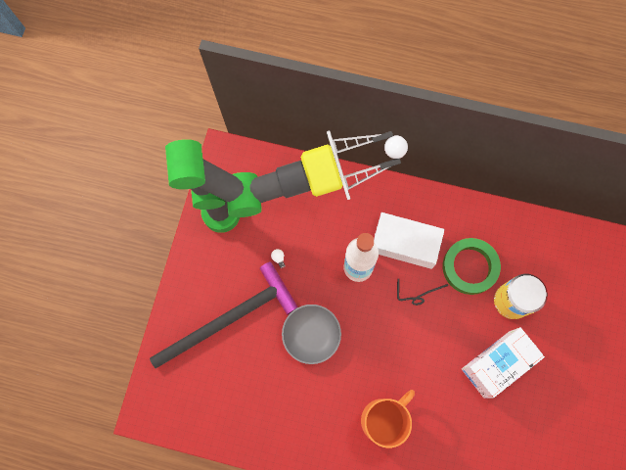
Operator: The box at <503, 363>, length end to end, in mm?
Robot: 134mm
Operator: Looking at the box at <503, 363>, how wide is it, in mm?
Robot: 73mm
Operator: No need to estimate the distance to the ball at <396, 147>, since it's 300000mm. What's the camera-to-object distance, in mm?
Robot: 300000mm can't be right. It looks like about 1128mm.
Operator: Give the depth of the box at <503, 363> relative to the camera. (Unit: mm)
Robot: 1228mm
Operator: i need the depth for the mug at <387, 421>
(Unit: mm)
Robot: 1280mm
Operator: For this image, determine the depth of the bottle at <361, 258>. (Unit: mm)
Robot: 1186mm
